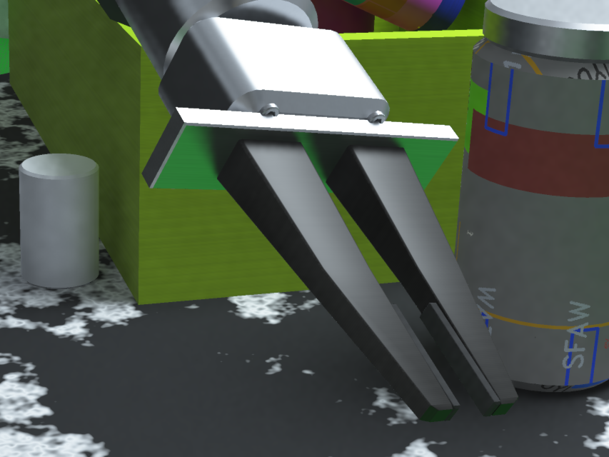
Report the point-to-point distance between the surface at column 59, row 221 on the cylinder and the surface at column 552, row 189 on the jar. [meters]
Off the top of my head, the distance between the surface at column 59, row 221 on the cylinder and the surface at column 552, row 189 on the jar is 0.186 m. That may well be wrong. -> 0.229
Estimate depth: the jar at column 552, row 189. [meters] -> 0.558
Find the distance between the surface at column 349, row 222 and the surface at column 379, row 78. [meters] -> 0.07
